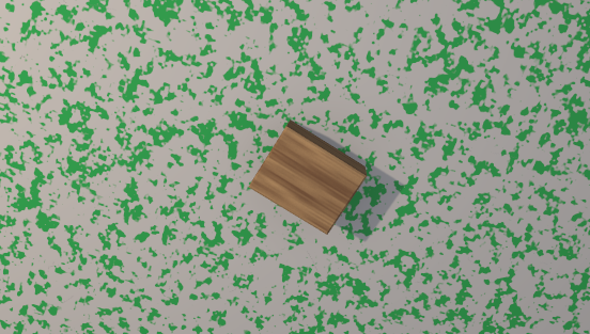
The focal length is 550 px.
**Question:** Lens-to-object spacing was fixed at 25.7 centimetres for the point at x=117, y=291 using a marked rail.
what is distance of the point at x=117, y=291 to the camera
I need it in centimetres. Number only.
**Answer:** 25.7

